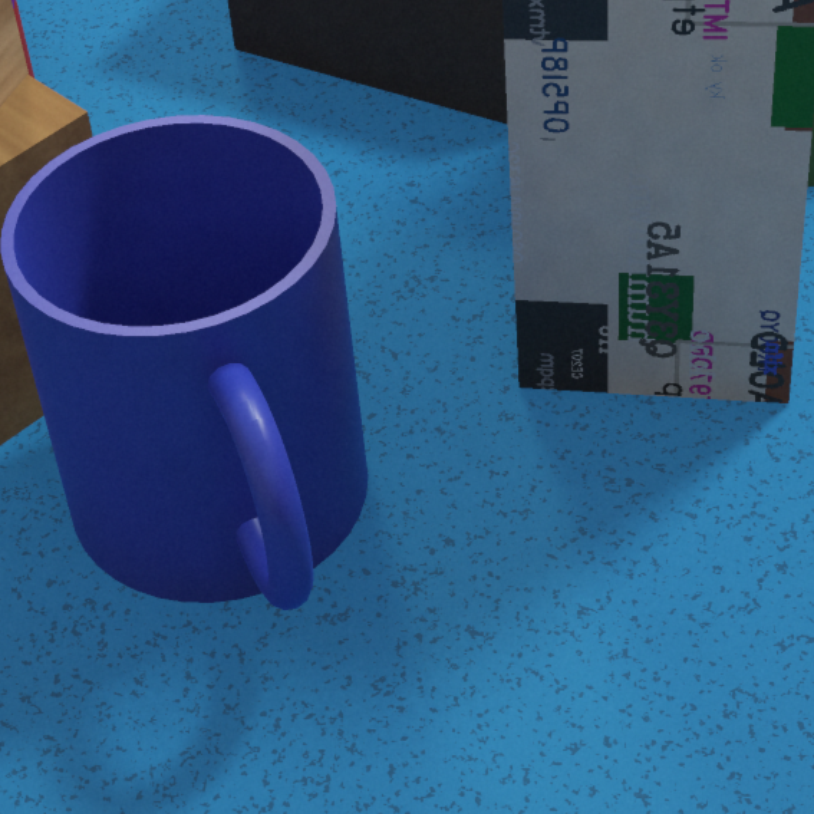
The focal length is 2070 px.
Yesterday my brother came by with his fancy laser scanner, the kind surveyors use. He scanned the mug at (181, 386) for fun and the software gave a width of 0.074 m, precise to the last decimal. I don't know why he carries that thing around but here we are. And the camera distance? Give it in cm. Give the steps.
Actual span ≈ 7.4 cm (your figure)
Endpoints: (36, 385), (351, 348)
Span in the image = √((351 − 36)² + (385 − 348)²) = 317 px
Distance from the camera = focal length × actual span ÷ span in the image = 2070 × 7.4 ÷ 317 = 48.3 cm
